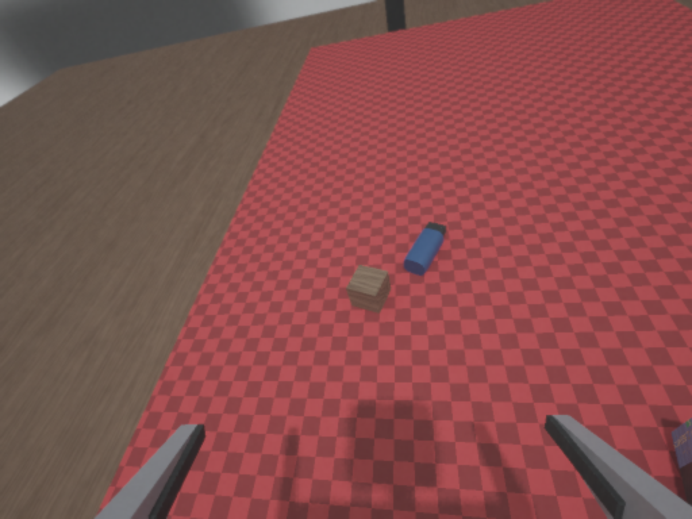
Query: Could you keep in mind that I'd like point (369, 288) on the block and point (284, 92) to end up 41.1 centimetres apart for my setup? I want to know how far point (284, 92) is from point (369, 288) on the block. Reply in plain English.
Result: 257.6 centimetres
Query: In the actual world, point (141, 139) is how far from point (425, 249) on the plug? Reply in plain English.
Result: ~273.1 centimetres
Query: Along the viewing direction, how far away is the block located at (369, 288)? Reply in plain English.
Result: The camera is 29 centimetres from the block located at (369, 288).
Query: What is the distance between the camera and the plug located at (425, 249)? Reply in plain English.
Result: 31.7 centimetres from the camera.
